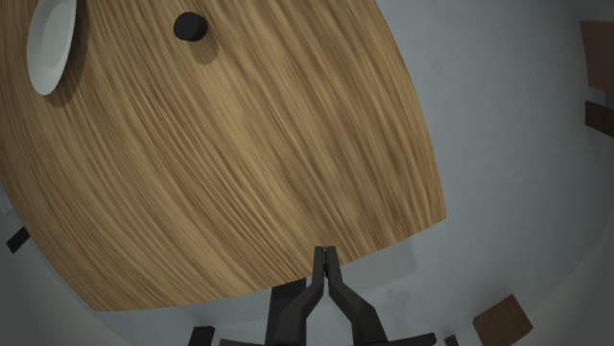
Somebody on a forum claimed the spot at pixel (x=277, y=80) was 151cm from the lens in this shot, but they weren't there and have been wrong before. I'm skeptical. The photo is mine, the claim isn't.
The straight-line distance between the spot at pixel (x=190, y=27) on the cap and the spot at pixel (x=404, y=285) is 158.3cm.
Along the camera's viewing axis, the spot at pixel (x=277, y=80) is 19.1cm out.
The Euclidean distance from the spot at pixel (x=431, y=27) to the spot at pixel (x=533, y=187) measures 125.6cm.
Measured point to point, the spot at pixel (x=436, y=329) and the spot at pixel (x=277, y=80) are 257.9cm apart.
